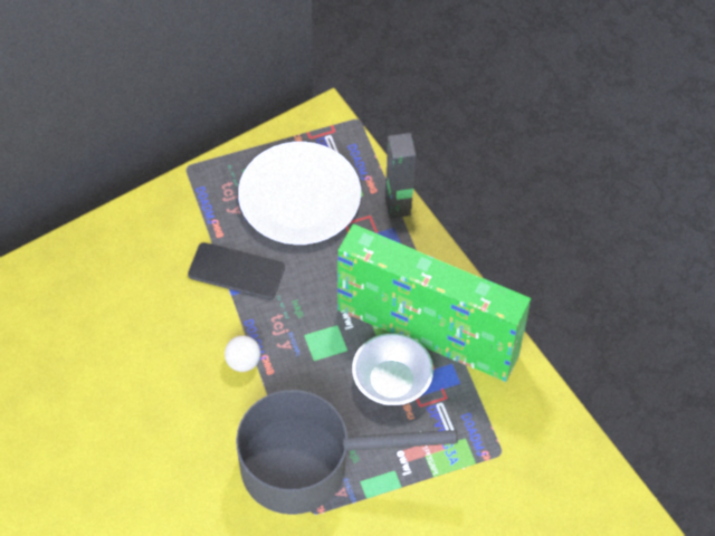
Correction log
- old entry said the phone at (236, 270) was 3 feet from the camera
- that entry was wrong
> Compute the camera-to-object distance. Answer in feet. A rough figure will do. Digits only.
10
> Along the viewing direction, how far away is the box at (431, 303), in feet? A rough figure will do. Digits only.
9
